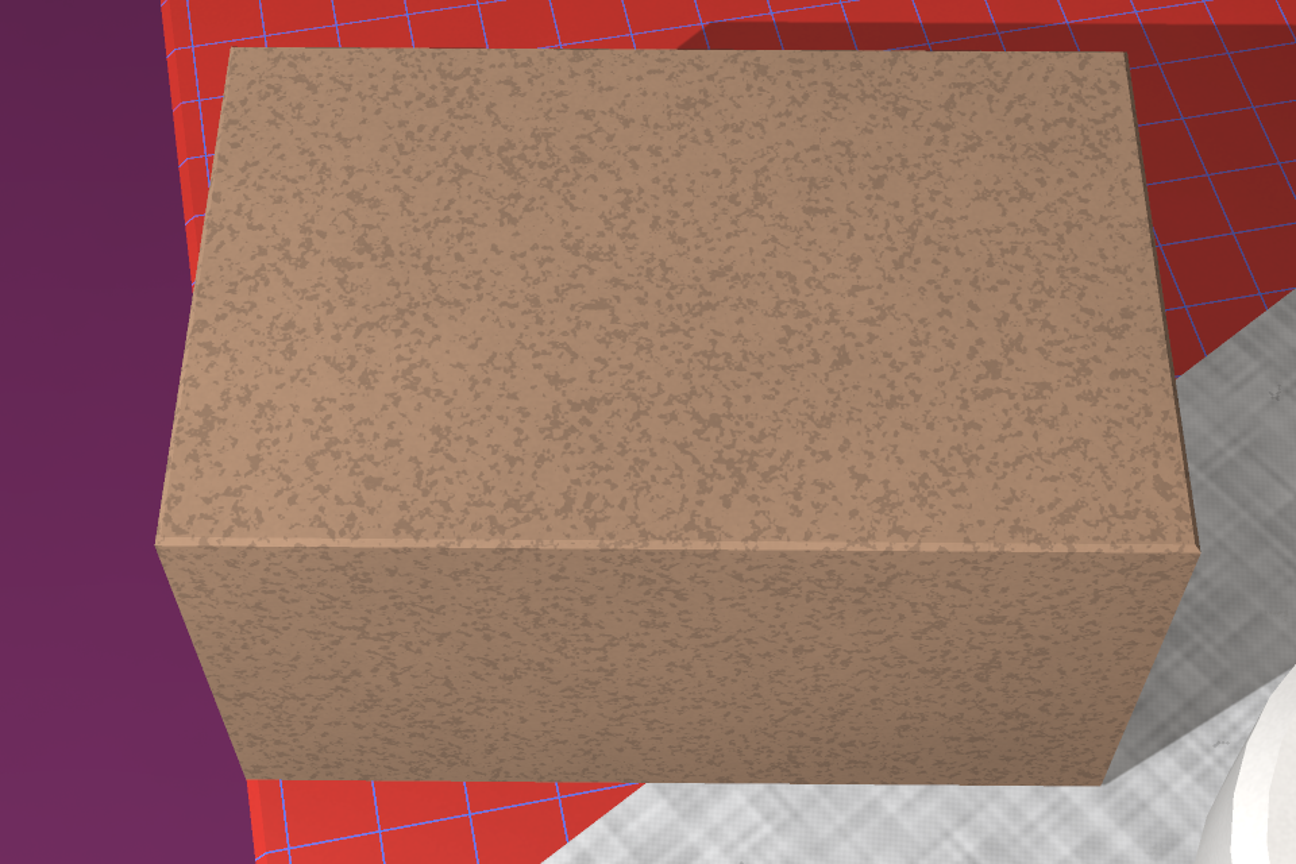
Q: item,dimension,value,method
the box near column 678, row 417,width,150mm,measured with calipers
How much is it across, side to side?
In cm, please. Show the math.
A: Real span: about 15.0 cm (your figure)
No estimate is needed, so the answer is 15.0 cm.
